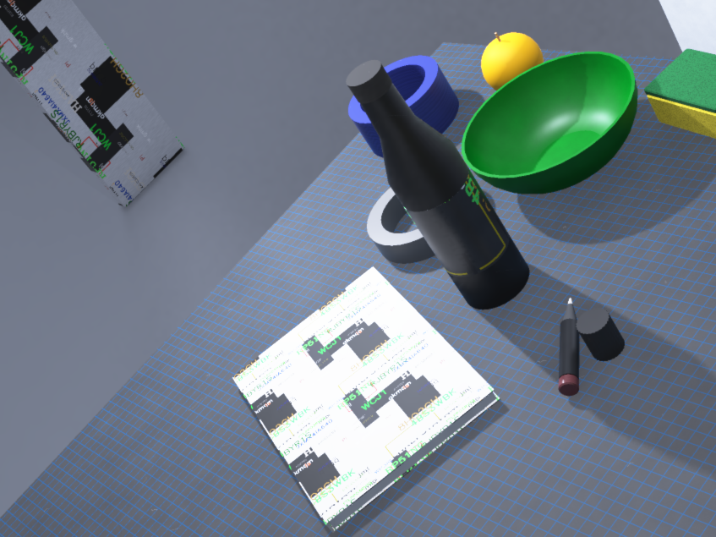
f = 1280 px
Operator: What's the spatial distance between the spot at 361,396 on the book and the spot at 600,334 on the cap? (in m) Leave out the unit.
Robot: 0.216
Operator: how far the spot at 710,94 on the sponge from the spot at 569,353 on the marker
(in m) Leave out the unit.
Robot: 0.262
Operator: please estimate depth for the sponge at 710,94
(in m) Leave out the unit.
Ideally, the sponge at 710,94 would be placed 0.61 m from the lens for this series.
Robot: 1.048
